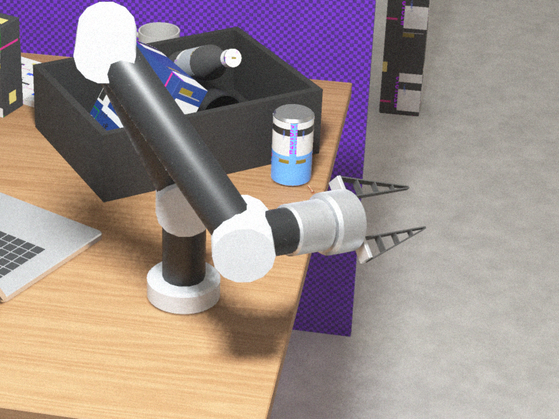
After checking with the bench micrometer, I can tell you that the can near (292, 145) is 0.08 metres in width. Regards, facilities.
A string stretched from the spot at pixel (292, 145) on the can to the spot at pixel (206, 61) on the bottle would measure 0.27 metres.
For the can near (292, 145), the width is 0.08 metres.
